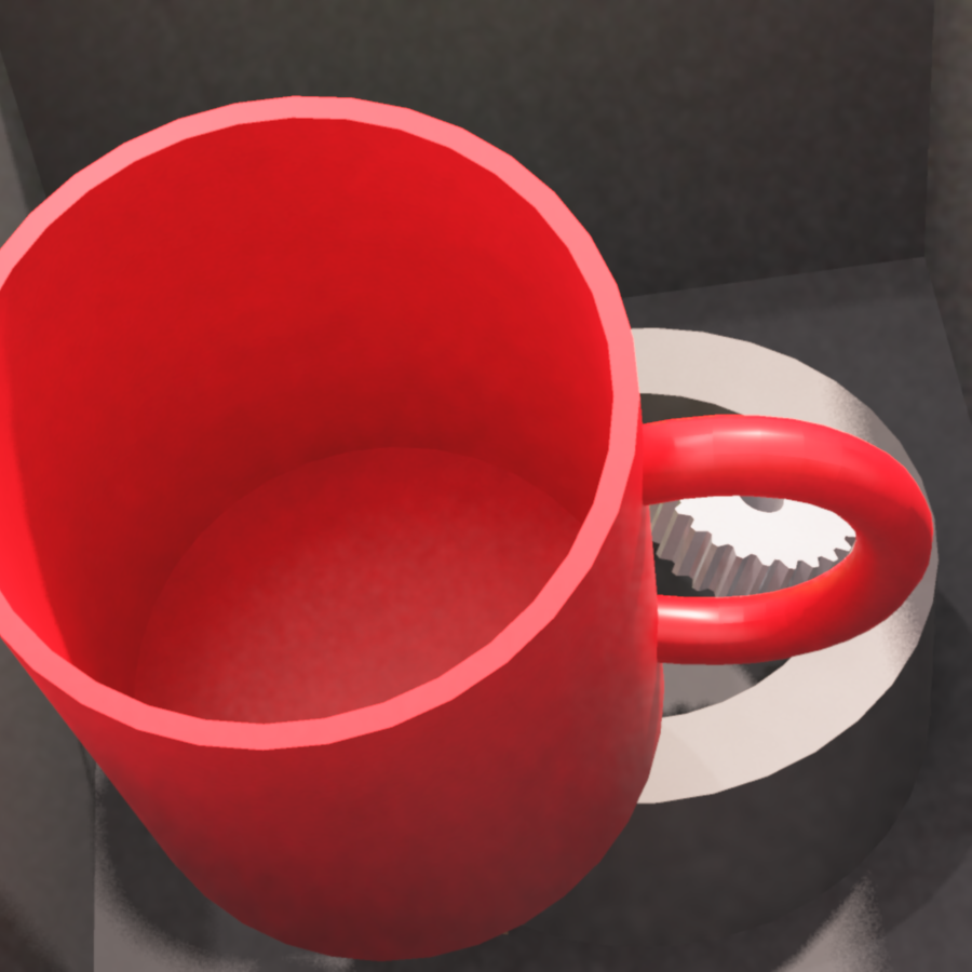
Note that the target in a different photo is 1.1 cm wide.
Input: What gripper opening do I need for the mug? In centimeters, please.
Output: The span of the mug from edge to edge is 8.7cm.
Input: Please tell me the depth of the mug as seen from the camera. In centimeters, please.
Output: The depth at the mug is 41.8cm.
